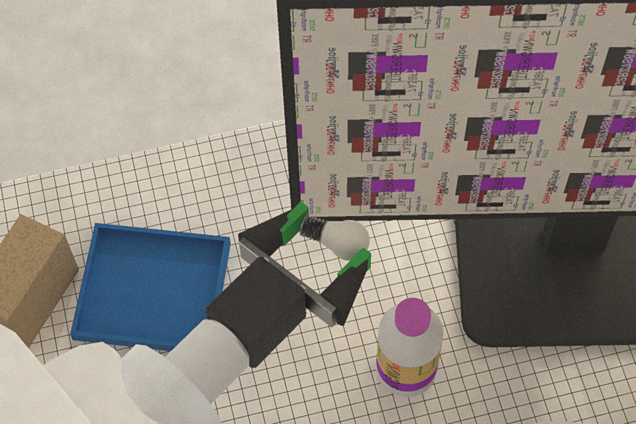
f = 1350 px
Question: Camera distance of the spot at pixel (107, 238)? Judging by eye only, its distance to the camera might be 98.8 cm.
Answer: The camera is 129.4 cm from the spot at pixel (107, 238).

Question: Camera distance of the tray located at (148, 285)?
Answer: 127.1 cm from the camera.

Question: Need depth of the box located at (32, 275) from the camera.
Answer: 119.4 cm or so.

